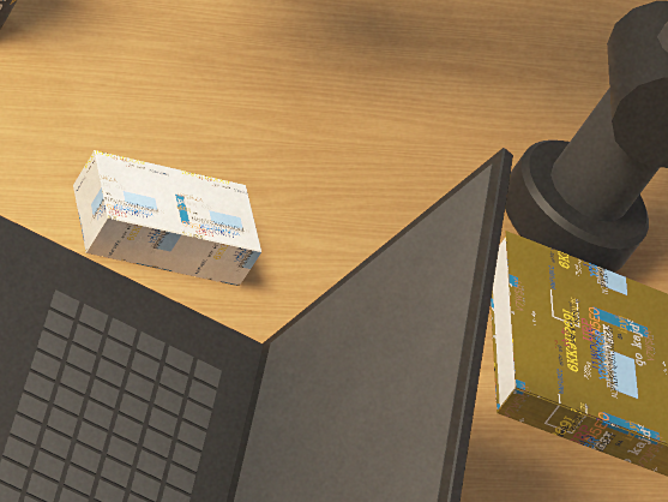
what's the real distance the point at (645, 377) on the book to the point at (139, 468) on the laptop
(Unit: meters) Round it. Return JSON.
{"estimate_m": 0.4}
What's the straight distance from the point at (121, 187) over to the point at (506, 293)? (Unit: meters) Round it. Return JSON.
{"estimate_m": 0.3}
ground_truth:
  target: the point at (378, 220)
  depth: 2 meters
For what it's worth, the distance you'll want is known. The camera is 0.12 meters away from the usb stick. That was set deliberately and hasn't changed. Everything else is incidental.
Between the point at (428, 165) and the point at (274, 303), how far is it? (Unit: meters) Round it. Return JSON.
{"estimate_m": 0.2}
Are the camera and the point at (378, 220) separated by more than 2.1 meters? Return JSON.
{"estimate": false}
